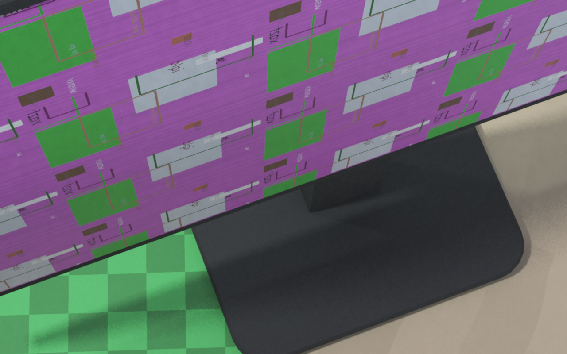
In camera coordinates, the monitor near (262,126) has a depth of 70.2 cm.
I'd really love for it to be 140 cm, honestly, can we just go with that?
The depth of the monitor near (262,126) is 70.2 cm.
